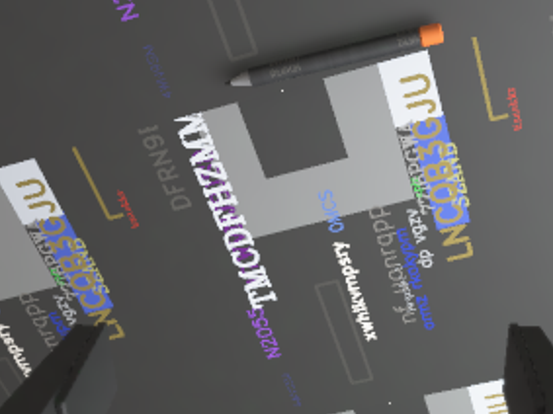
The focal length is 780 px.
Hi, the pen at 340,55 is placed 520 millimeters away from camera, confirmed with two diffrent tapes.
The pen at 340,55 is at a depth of 520 millimeters.
